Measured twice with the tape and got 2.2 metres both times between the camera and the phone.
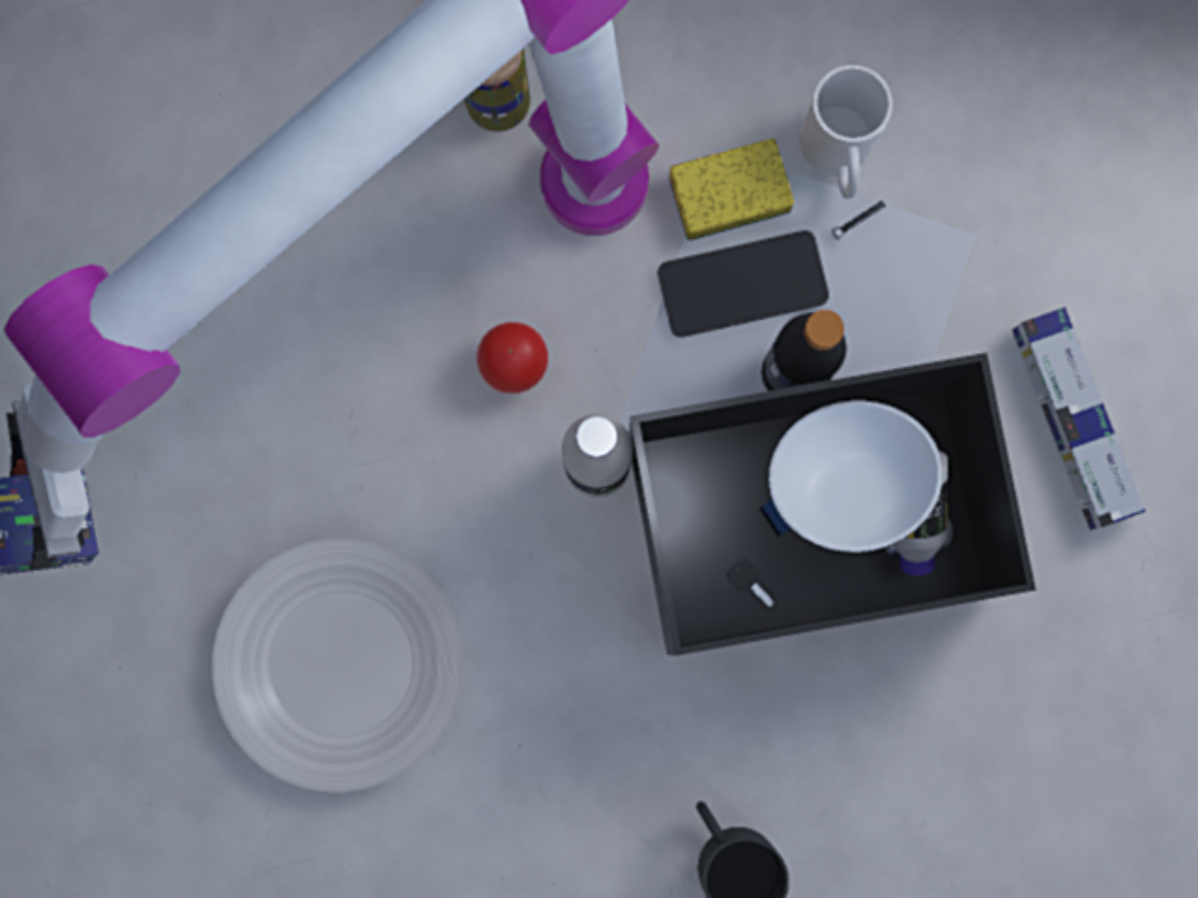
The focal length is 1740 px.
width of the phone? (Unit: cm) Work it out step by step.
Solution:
Distance from the camera ≈ 220.0 cm (as stated)
Edges: (734, 245), (751, 320)
Apparent size = √((751 - 734)² + (320 - 245)²) = 77 px
Physical size = distance from the camera × apparent size / focal length = 220.0 × 77 / 1740 = 9.7 cm
